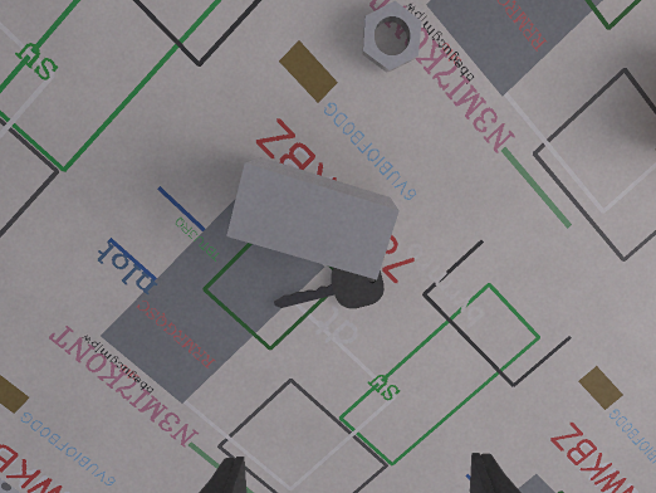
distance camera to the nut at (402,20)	260 mm.
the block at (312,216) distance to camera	242 mm.
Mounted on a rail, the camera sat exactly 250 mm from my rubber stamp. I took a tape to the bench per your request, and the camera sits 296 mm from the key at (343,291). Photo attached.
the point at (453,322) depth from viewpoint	301 mm.
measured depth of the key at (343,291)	296 mm.
